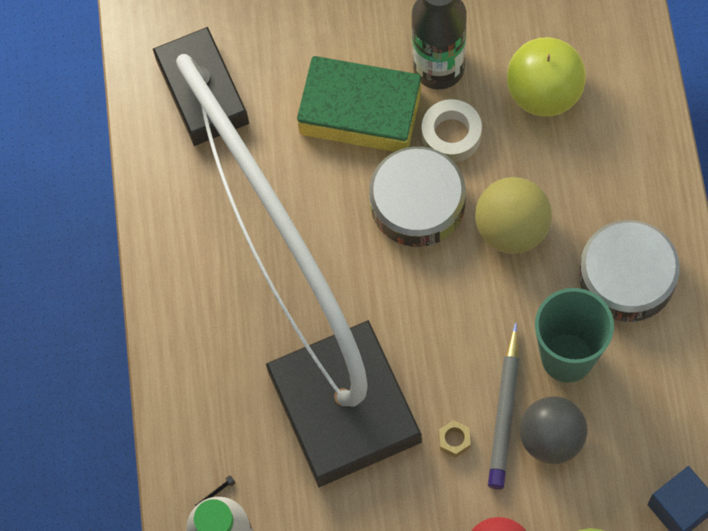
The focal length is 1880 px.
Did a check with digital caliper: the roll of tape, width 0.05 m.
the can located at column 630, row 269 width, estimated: 0.08 m
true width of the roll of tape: 0.05 m
